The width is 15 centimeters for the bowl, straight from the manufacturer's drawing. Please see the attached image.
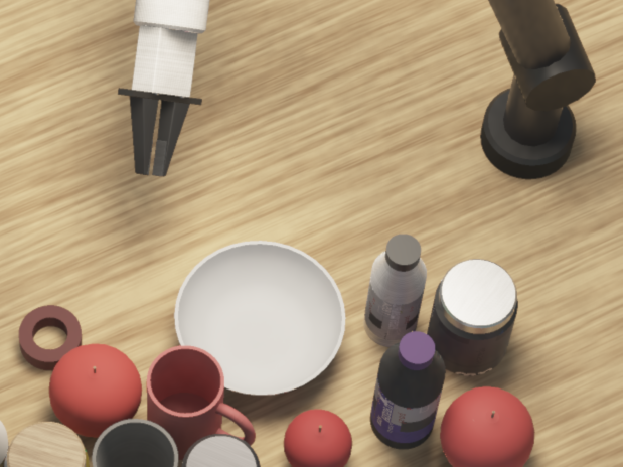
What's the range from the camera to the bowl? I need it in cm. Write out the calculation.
Actual span ≈ 15.0 cm (from the question)
Endpoints: (203, 259), (320, 371)
Span in the image = √((320 − 203)² + (371 − 259)²) = 162 px
Focal length ≈ 2600 px
Depth = focal length × actual span / span in the image = 2600 × 15.0 / 162 = 240.7 cm
